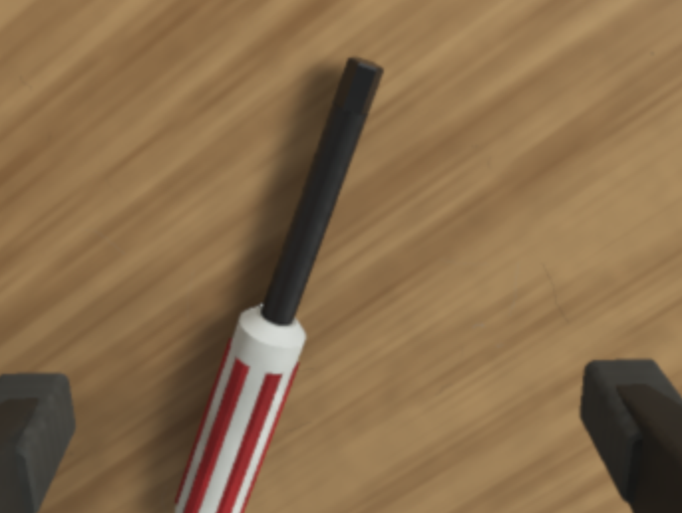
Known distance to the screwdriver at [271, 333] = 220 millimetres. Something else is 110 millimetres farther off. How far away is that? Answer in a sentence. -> That comes to 330 millimetres.
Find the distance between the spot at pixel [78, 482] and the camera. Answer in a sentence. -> It's 259 millimetres away.
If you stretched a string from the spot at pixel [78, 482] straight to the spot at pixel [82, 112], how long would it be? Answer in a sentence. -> I get 120 millimetres.
